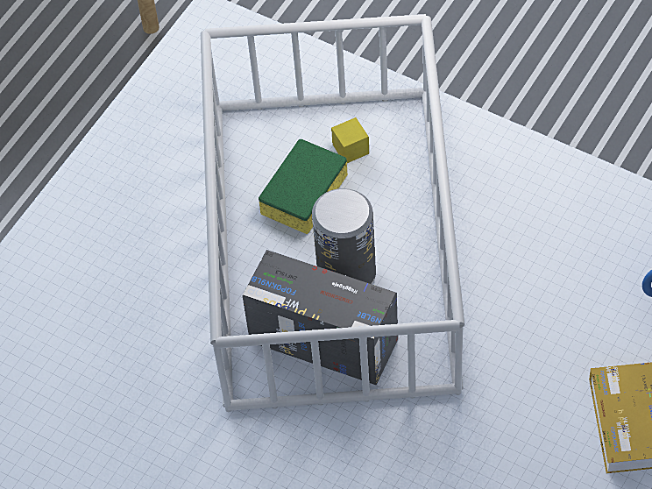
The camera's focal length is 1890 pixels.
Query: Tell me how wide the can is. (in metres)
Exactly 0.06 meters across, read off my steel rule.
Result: 0.06
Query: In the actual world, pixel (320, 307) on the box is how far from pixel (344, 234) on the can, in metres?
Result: 0.08
